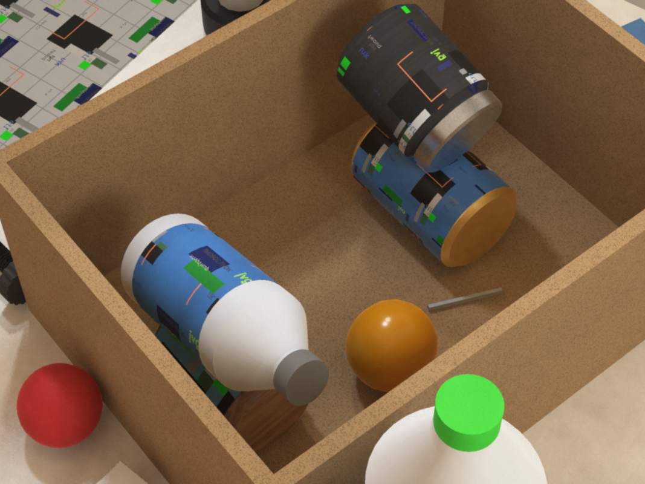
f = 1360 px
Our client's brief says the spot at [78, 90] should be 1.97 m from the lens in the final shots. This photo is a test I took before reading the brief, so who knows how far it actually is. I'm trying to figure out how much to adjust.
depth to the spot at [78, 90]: 2.18 m
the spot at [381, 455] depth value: 0.65 m
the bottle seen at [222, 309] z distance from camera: 0.8 m
